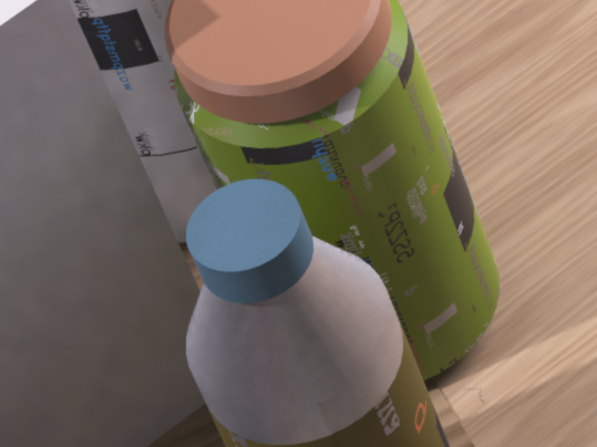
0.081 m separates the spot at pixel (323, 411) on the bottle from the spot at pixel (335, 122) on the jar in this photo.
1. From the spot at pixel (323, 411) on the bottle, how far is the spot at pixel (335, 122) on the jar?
0.081 m
